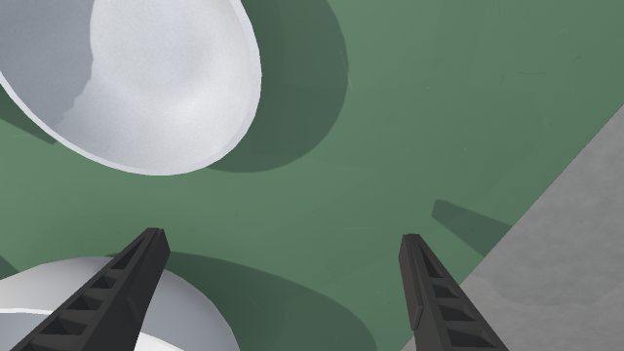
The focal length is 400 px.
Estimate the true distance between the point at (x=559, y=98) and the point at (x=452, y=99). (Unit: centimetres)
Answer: 4.2 centimetres
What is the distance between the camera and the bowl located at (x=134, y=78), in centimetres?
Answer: 16.2 centimetres
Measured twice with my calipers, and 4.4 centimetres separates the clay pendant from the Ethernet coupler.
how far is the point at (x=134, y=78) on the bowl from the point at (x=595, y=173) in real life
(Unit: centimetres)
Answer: 145 centimetres
